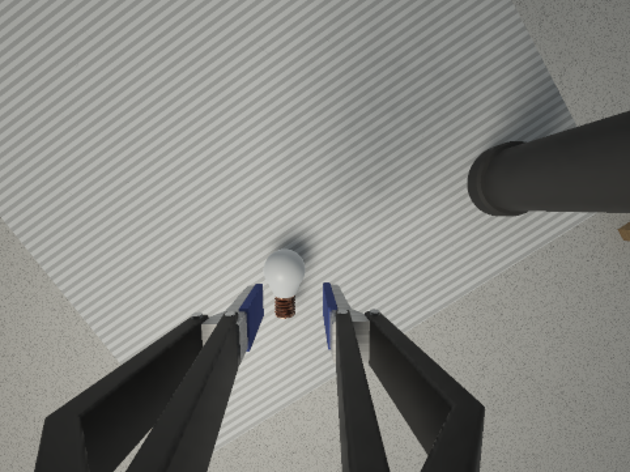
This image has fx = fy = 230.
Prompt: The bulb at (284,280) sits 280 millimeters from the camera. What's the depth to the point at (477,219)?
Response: In camera coordinates, the point at (477,219) has a depth of 330 millimeters.

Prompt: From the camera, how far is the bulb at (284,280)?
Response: The distance between the lens and the bulb at (284,280) is 280 millimeters.

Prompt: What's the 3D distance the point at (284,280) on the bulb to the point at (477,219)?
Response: From the point at (284,280) on the bulb to the point at (477,219) it is 280 millimeters.

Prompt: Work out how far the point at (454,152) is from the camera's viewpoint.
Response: The distance between the lens and the point at (454,152) is 319 millimeters.

